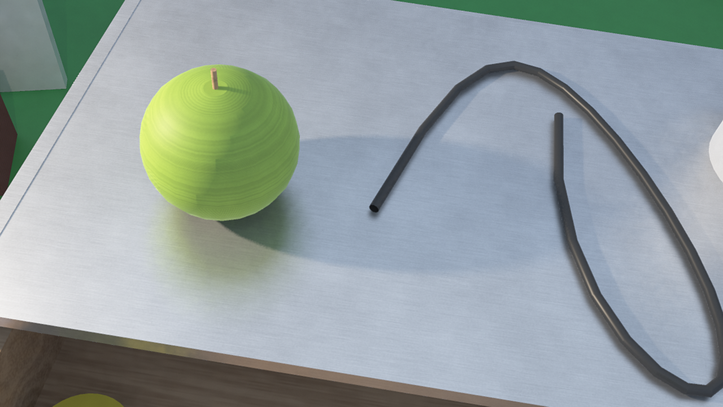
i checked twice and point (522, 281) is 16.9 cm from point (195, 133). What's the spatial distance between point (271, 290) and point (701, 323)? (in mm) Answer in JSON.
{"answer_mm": 204}

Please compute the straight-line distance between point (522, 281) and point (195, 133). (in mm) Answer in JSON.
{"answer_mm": 169}

